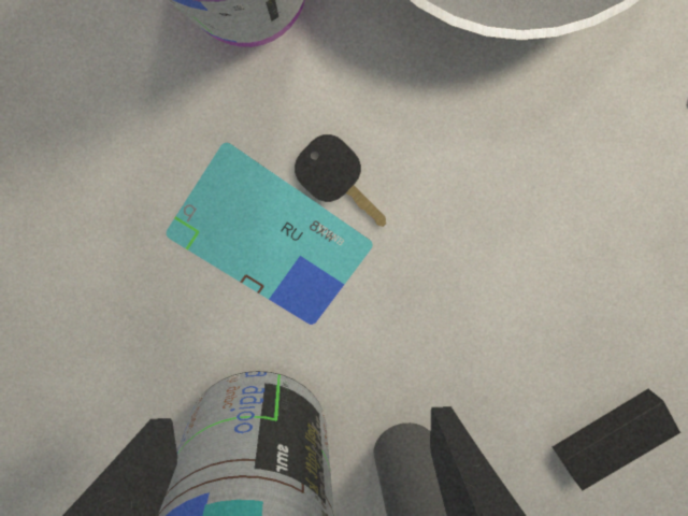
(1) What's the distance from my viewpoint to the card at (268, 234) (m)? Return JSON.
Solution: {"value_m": 0.231}
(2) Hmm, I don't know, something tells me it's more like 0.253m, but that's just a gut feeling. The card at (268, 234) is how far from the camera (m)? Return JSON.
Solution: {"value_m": 0.231}
